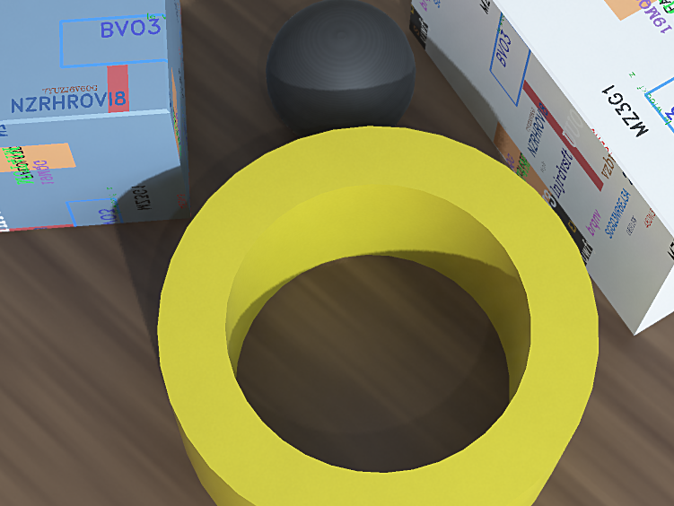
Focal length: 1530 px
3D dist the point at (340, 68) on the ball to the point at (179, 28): 6.5cm.
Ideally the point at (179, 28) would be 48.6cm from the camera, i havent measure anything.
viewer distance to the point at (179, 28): 45.6cm.
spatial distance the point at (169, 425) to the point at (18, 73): 10.4cm.
